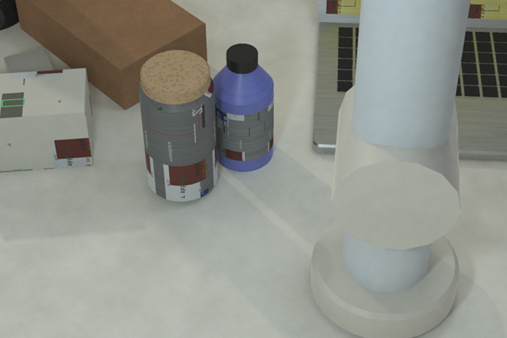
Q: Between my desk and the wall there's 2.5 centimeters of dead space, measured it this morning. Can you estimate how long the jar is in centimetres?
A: 14.8 centimeters
